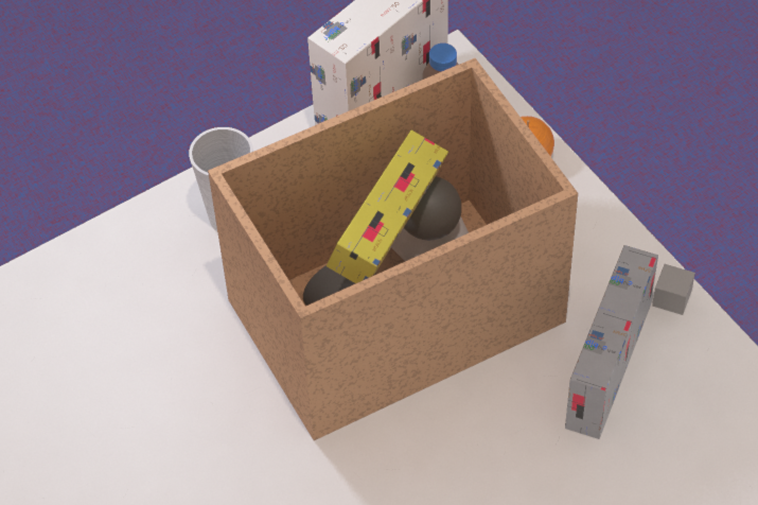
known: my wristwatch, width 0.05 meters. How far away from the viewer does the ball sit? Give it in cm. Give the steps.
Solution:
Physical span ≈ 4.4 cm
Edges: (420, 202), (456, 224)
Span in the image = √((456 - 420)² + (224 - 202)²) = 42 px
Focal length ≈ 1930 px
Distance from the camera = focal length · physical span / span in the image = 1930 · 4.4 / 42 = 202.2 cm
